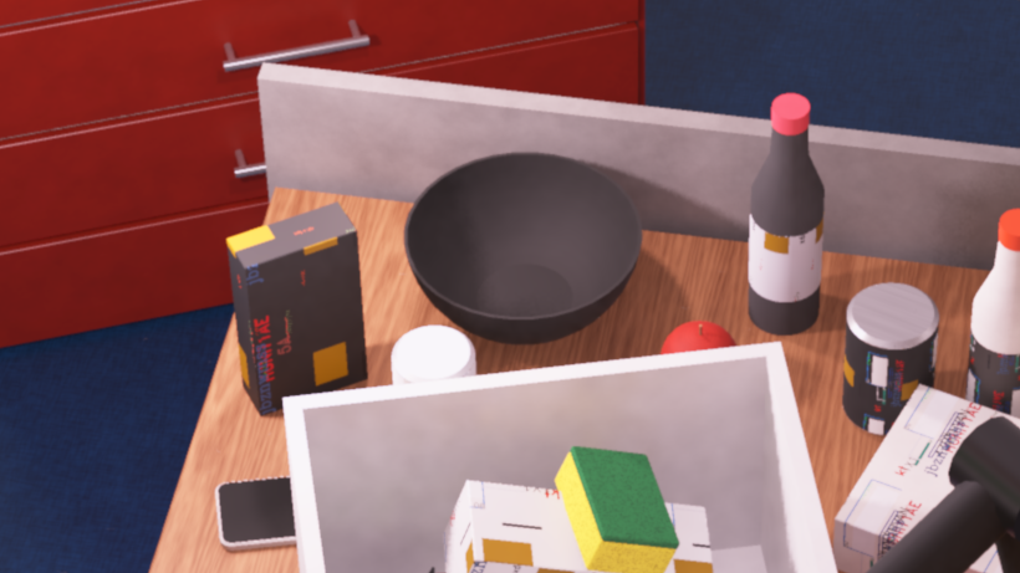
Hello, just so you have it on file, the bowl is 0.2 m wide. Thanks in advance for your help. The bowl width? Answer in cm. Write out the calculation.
Real size ~ 20.0 cm (from the question)
No estimate is needed, so the answer is 20.0 cm.
